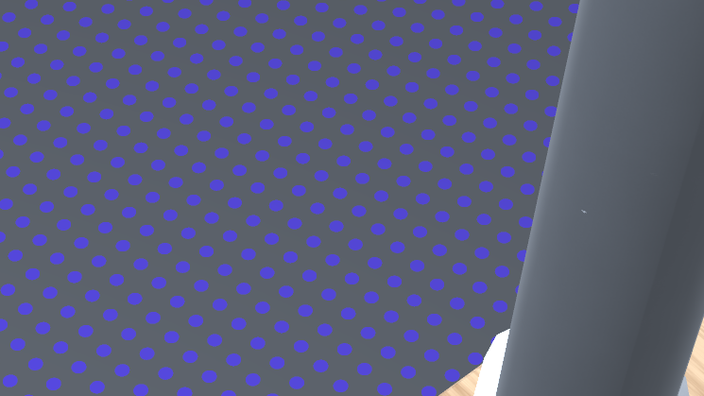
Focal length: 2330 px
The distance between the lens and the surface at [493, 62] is 200.4 centimeters.
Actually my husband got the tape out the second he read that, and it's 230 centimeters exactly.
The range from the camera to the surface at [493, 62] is 230 centimeters.
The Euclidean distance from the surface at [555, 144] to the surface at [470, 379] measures 40.1 centimeters.
